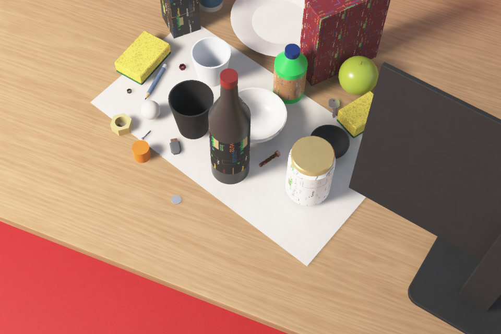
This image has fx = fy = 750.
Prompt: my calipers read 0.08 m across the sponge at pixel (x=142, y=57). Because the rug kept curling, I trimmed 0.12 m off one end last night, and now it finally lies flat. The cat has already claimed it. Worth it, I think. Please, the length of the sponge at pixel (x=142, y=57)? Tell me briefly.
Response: 0.12 m.

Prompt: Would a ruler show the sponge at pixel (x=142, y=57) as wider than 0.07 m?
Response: yep

